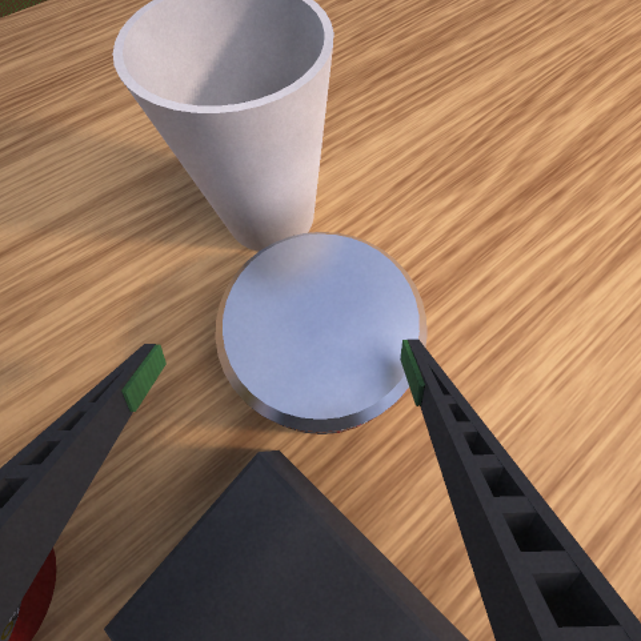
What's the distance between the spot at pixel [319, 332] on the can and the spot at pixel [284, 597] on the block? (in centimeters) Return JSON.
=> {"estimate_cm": 7.8}
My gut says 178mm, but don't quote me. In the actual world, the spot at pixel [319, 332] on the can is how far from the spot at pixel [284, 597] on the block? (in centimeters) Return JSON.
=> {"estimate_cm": 7.8}
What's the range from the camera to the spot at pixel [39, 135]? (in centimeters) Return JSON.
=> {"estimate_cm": 21.7}
